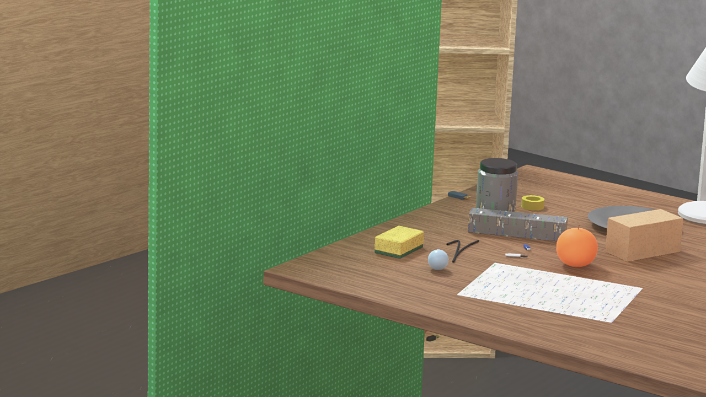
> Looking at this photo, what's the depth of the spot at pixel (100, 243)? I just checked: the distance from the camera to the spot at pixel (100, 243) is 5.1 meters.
The depth is 5.1 meters.
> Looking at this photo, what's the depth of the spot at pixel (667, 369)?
Depth: 2.6 meters.
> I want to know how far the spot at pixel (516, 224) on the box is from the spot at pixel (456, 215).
0.14 meters
